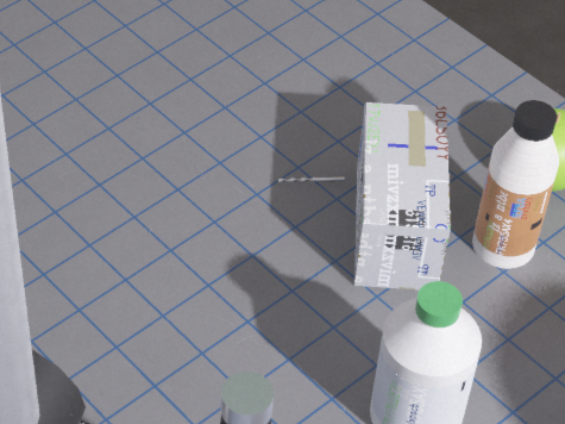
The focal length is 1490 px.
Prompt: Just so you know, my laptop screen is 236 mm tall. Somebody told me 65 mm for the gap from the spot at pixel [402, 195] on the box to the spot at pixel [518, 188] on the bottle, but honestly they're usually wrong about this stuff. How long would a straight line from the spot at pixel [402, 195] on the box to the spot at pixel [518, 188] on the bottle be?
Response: 86 mm

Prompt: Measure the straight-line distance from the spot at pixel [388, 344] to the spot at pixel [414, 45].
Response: 426 mm

